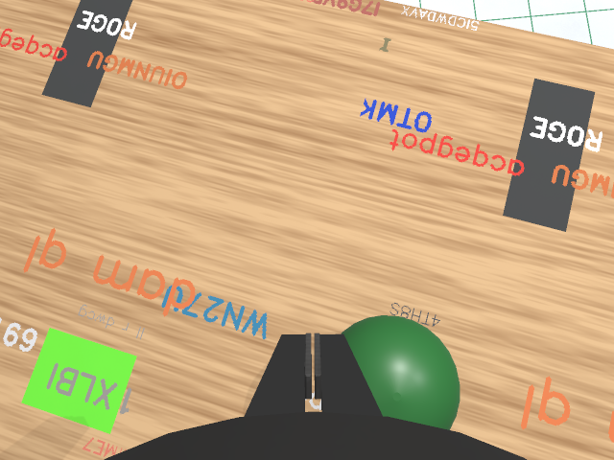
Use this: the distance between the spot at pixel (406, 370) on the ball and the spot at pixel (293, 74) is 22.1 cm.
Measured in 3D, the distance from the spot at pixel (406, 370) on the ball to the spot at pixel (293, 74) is 22.1 cm.
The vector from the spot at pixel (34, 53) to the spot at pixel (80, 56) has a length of 3.7 cm.
